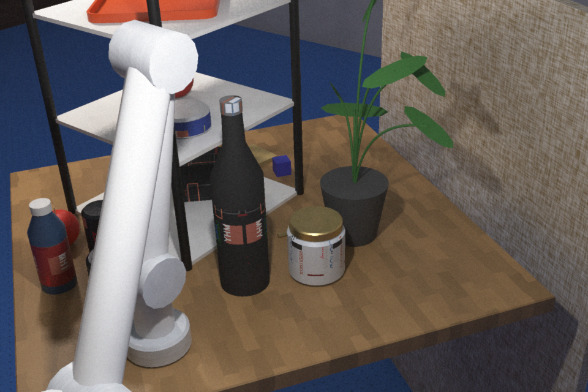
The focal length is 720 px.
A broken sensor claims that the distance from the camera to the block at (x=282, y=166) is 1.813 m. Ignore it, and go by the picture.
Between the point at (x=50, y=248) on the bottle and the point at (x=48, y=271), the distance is 0.041 m.
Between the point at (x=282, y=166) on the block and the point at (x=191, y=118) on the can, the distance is 0.313 m.
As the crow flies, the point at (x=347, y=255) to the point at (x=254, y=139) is 0.466 m.
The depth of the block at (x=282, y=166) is 1.377 m.
